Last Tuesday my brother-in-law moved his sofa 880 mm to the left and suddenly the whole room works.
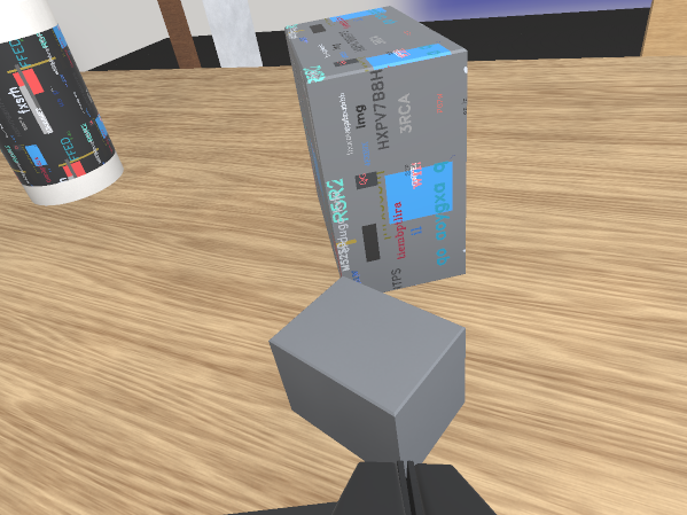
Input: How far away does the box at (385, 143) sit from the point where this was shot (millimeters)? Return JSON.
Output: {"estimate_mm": 165}
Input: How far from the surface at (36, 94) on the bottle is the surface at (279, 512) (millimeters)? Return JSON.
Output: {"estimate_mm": 295}
